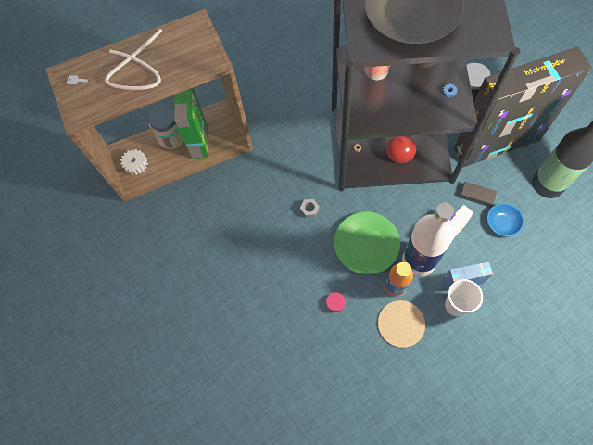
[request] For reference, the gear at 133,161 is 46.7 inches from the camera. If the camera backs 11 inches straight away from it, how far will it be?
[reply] That comes to 57.7 inches.
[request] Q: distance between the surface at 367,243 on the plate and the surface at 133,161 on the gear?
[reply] I get 20.1 inches.
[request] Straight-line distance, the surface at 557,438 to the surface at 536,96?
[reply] 22.8 inches
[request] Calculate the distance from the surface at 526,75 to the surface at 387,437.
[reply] Straight line: 25.7 inches.
